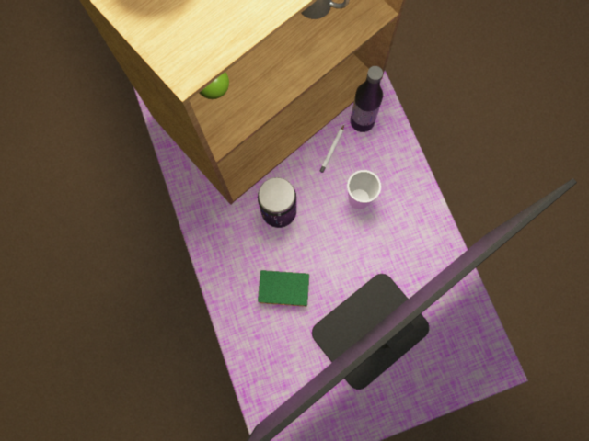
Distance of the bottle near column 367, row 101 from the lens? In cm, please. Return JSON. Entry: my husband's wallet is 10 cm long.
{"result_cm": 115.9}

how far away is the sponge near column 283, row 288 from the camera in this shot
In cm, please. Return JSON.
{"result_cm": 119.1}

